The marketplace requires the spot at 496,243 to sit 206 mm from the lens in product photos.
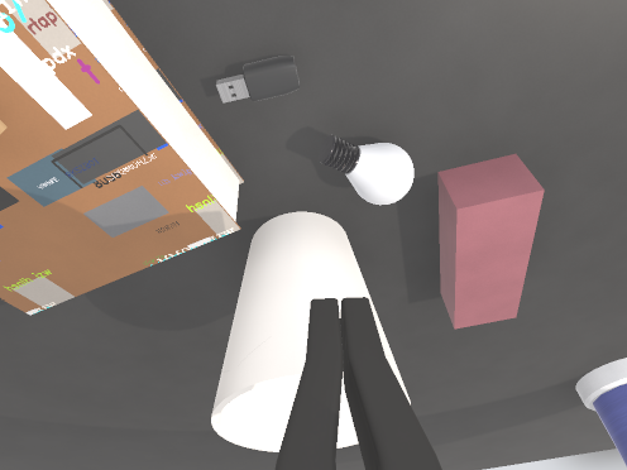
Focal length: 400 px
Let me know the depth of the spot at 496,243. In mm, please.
208
